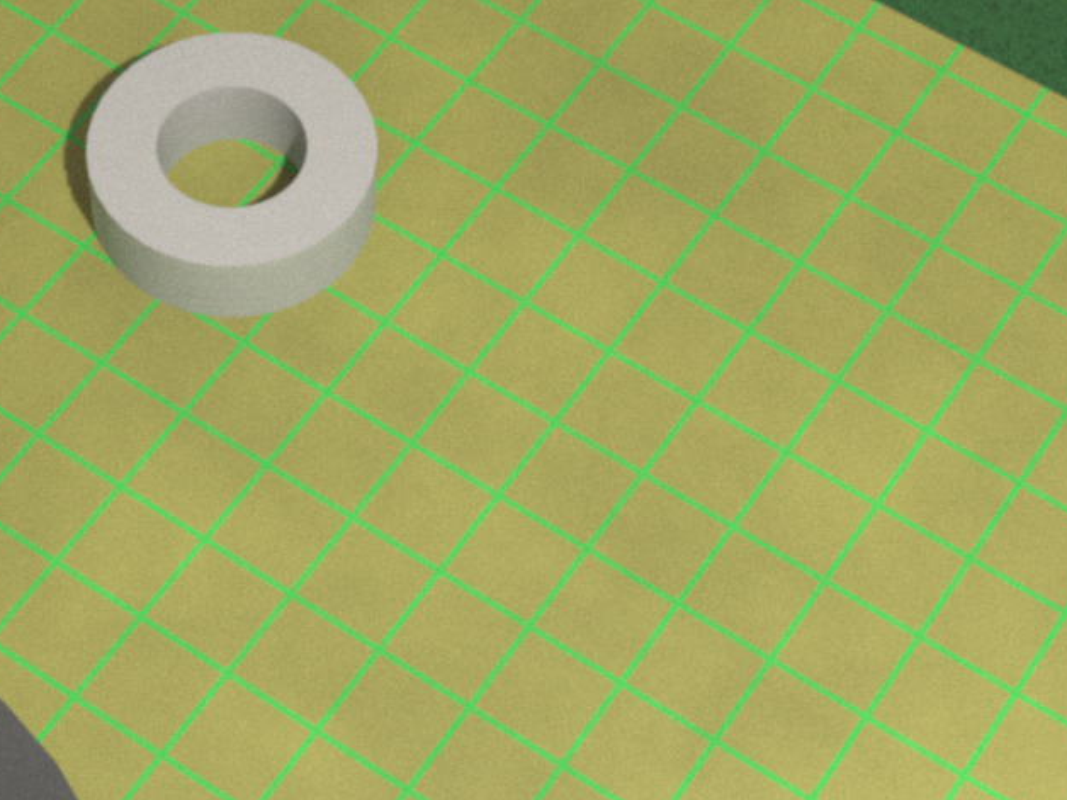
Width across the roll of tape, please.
The physical width of the roll of tape comes out to 6 centimetres.
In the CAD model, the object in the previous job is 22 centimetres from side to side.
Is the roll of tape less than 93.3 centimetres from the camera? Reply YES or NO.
YES.
